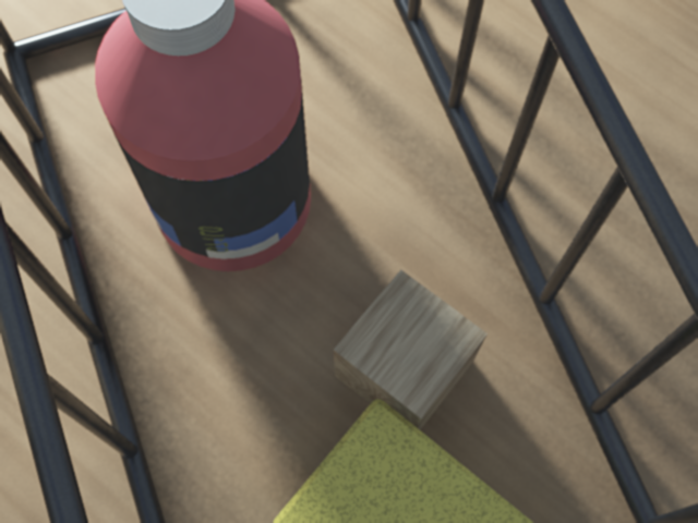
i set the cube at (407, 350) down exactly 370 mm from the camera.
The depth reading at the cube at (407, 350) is 370 mm.
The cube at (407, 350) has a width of 44 mm.
